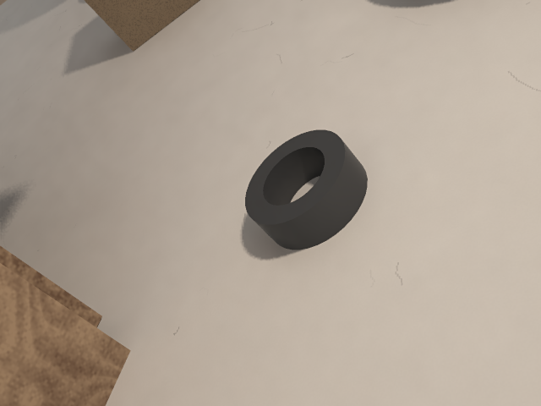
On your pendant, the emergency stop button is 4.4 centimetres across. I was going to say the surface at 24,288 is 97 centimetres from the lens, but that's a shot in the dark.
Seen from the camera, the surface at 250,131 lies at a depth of 37.2 centimetres.
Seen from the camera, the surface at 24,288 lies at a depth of 27.7 centimetres.
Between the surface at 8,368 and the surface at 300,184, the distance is 14.8 centimetres.
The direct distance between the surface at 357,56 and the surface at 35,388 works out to 22.5 centimetres.
